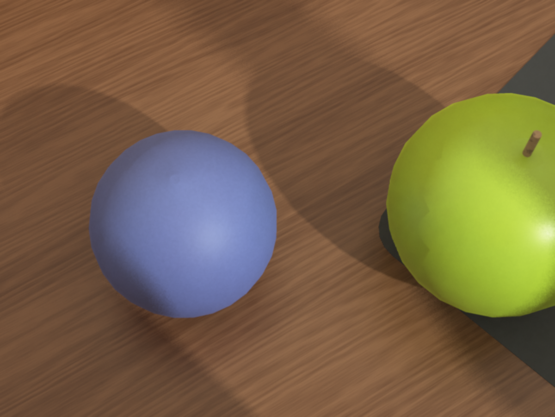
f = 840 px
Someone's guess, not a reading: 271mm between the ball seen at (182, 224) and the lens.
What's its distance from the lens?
roughly 235mm

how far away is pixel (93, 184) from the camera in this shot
roughly 303mm

